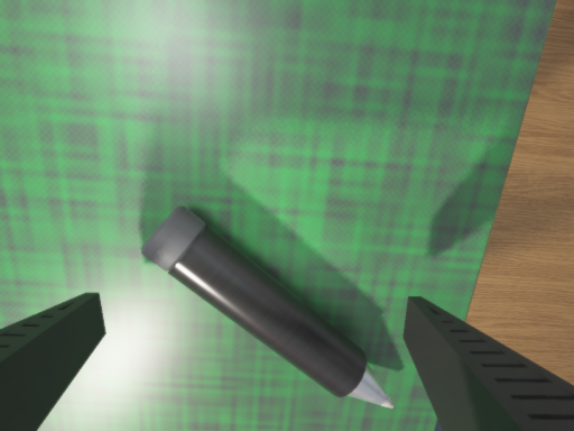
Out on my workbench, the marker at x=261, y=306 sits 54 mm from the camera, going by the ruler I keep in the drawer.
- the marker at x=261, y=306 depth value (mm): 54
